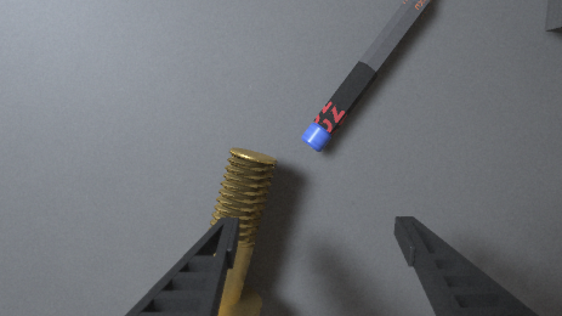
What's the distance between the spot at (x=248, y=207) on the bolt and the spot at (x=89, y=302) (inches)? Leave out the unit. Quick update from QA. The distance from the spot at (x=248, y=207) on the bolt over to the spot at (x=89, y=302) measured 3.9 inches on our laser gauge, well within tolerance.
3.9

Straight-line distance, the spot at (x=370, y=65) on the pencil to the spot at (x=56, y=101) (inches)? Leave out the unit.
5.9

